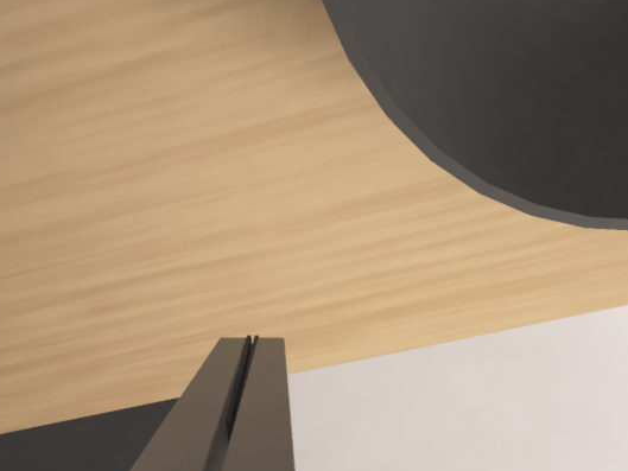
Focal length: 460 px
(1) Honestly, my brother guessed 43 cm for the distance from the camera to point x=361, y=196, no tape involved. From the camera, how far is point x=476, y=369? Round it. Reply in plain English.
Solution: The camera is 20 cm from point x=476, y=369.
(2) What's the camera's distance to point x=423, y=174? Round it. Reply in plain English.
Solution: It's 15 cm away.
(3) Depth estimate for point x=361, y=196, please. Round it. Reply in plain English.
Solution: Approximately 16 cm.
